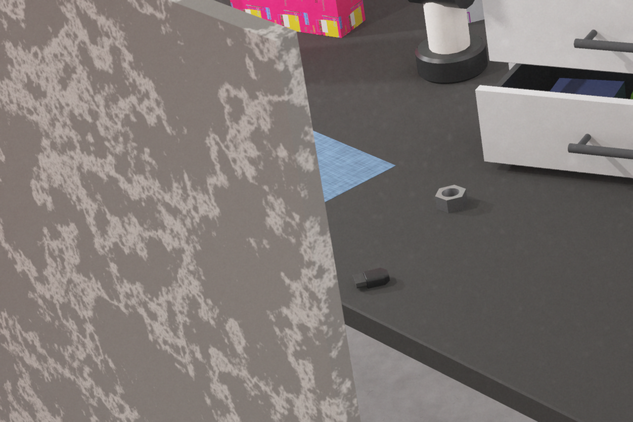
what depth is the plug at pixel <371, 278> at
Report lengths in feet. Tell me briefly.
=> 9 feet.
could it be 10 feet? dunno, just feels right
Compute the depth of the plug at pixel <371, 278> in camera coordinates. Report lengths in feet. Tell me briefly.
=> The plug at pixel <371, 278> sits about 9 feet away.
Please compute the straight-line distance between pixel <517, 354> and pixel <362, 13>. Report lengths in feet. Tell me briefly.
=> ~3 feet
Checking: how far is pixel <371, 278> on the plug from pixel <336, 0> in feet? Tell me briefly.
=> Approximately 2 feet.
